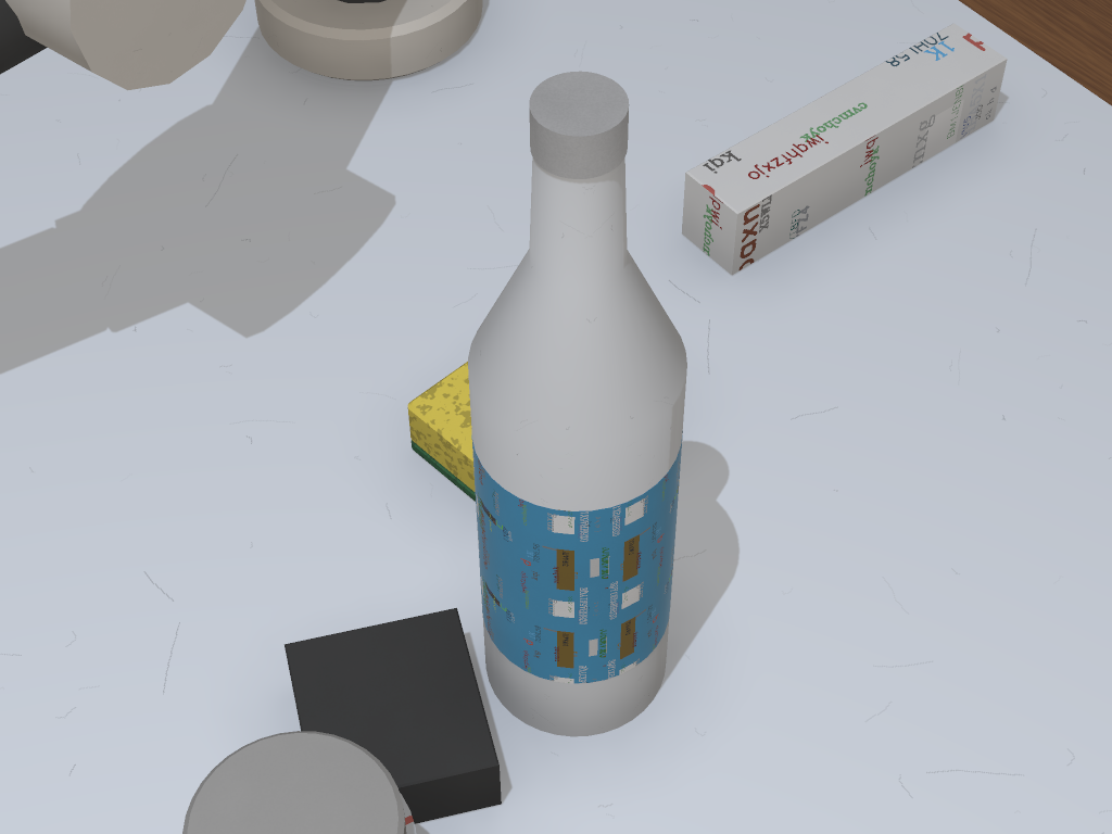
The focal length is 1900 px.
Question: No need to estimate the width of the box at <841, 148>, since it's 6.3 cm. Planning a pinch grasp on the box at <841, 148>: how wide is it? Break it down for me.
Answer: Actual size ≈ 6.3 cm, as given
Answer: 6.3 cm
